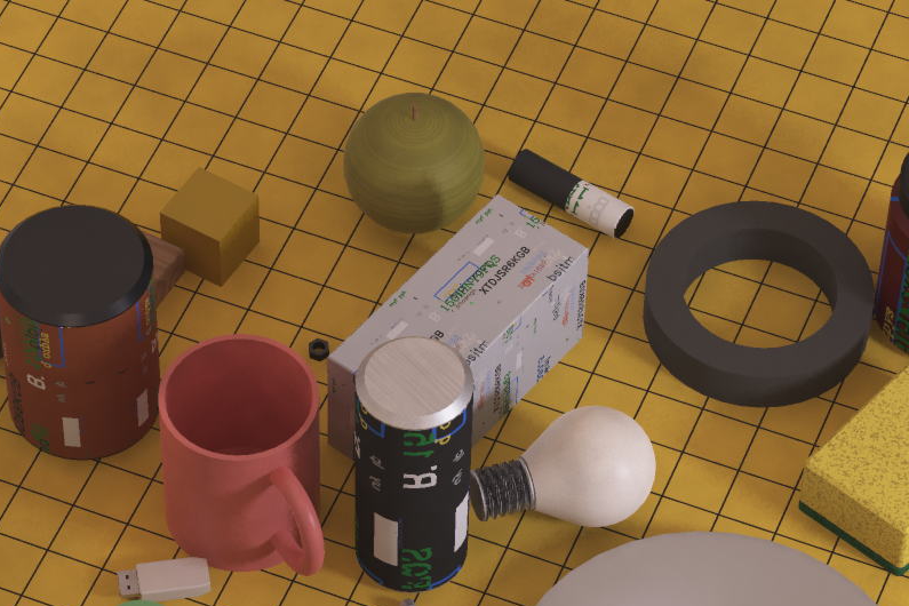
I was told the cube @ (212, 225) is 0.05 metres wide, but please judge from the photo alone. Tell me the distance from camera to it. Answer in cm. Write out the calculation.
Real span ≈ 4.8 cm
Opposite edges: (176, 194), (248, 254)
Span in pixels = sqrt((248 - 176)^2 + (254 - 194)^2) = 94 px
Focal length ≈ 4130 px
Distance from the camera = focal length * real span / span in pixels = 4130 * 4.8 / 94 = 210.9 cm
